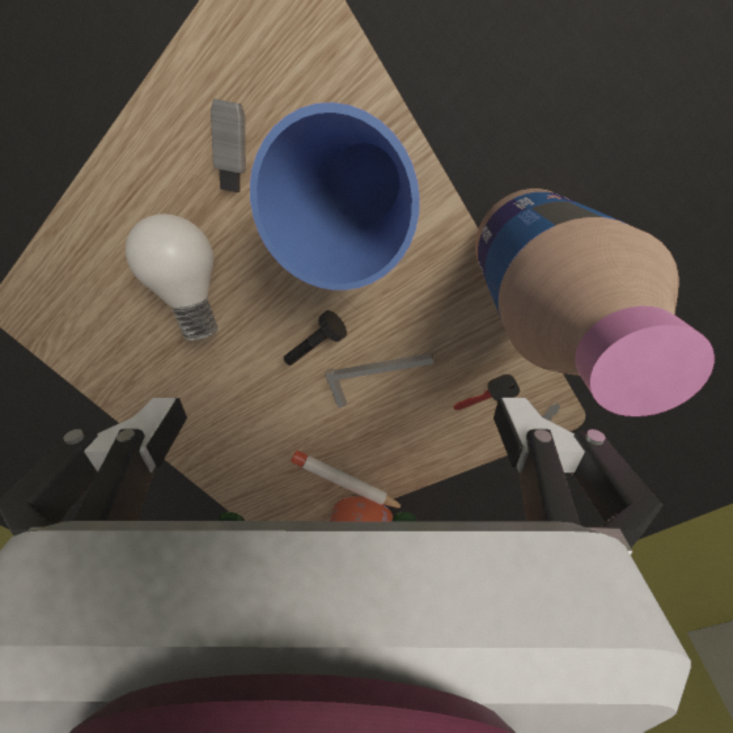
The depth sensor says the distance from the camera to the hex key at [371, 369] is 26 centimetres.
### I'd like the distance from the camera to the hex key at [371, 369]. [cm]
You said it's 26 centimetres.

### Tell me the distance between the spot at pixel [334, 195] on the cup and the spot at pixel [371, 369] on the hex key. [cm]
I get 11.3 centimetres.

